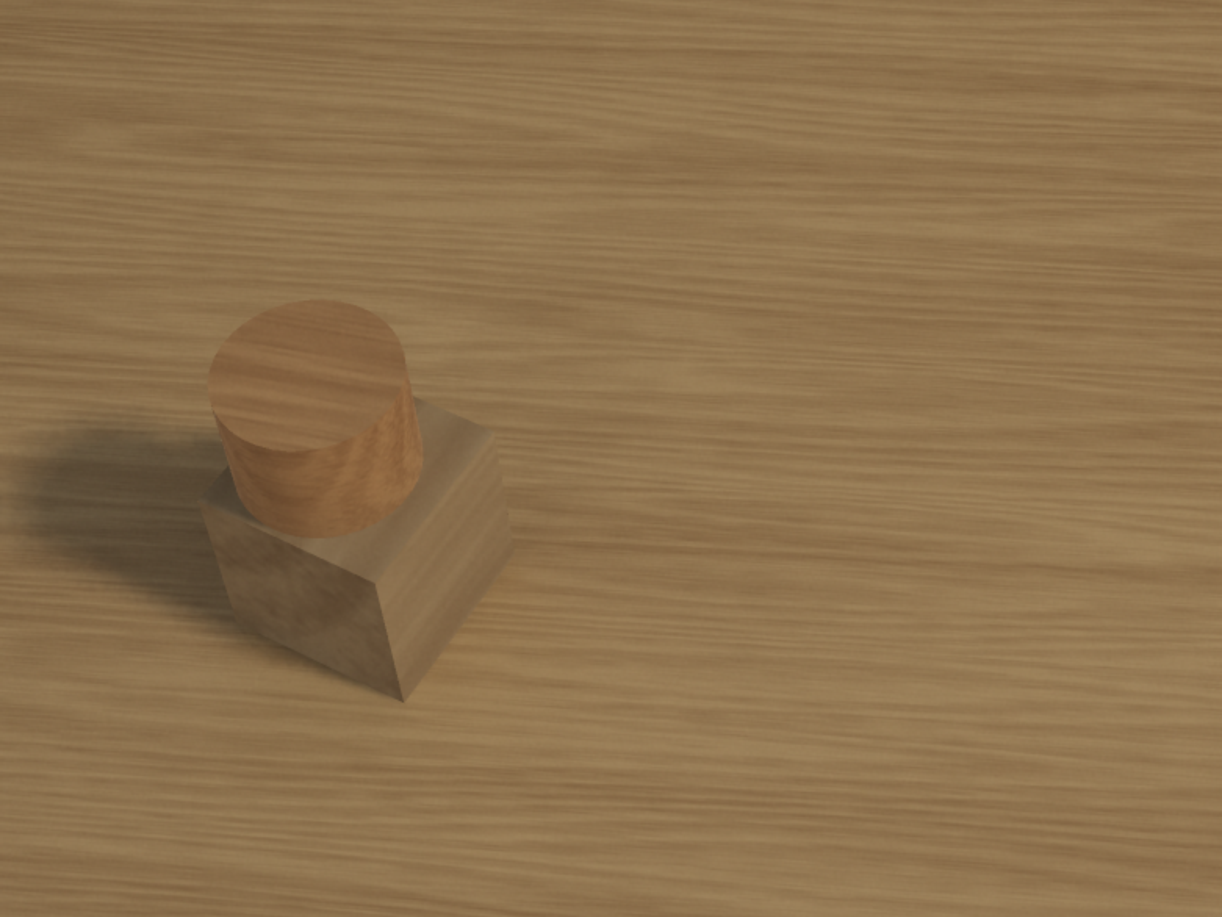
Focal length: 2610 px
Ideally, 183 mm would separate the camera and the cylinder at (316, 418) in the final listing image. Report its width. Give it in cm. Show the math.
Distance ≈ 39.6 cm
Opposite edges: (223, 442), (411, 395)
Apparent size = √((411 − 223)² + (442 − 395)²) = 194 px
Real size = distance × apparent size / focal length = 39.6 × 194 / 2610 = 2.9 cm
